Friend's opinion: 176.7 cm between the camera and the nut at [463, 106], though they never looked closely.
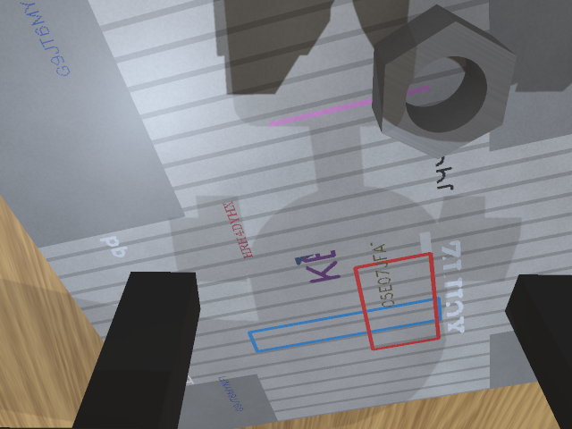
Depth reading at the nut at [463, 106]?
13.6 cm

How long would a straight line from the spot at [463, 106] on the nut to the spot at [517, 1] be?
2.9 cm

